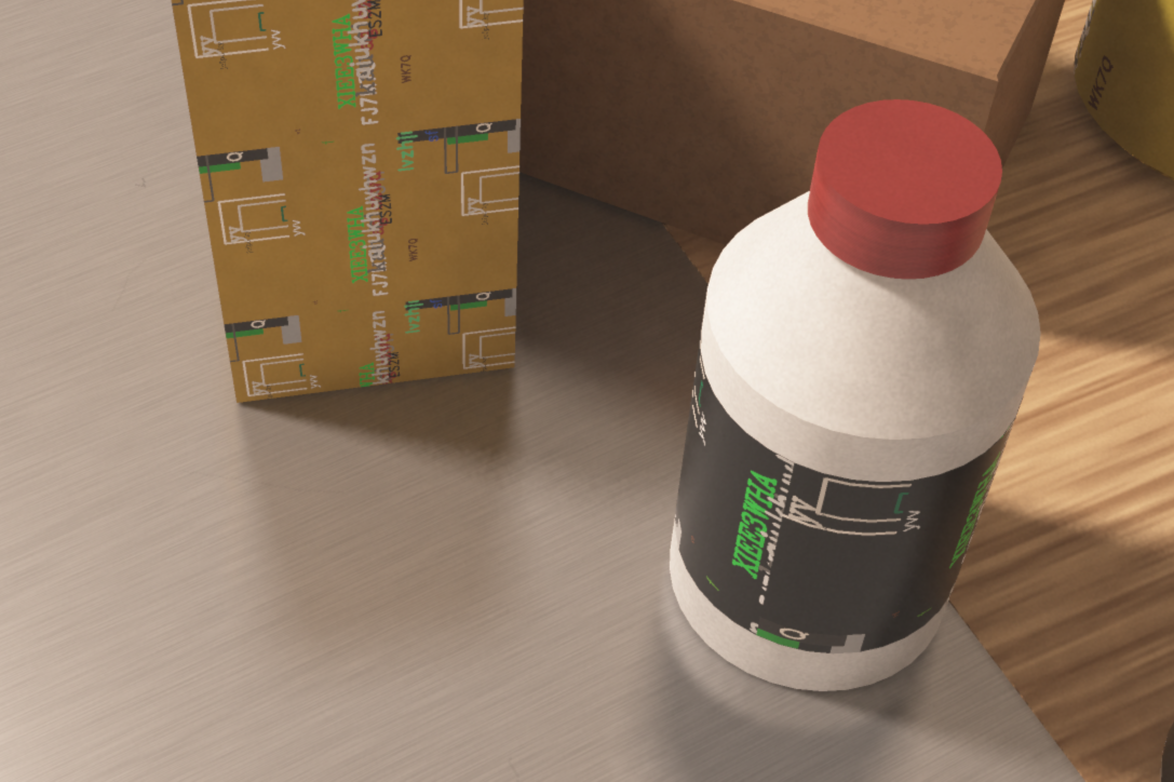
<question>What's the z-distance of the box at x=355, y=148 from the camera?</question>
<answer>about 36.9 cm</answer>
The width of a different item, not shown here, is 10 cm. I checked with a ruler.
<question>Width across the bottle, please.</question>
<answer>about 5.7 cm</answer>
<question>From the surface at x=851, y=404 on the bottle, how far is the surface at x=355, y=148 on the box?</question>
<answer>about 11.9 cm</answer>
